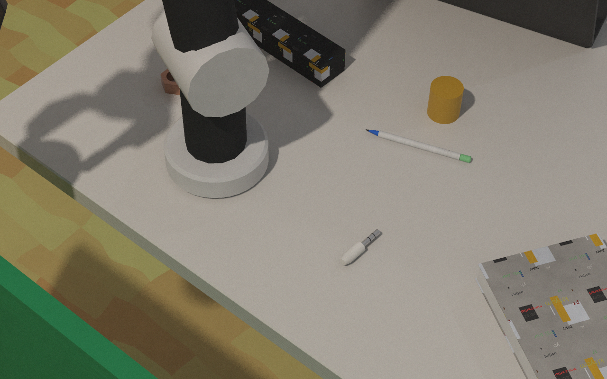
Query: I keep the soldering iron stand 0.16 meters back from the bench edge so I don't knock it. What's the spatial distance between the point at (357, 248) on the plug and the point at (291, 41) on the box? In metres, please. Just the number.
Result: 0.321
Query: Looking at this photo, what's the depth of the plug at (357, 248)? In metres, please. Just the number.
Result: 1.182
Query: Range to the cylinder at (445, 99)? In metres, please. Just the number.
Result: 1.293
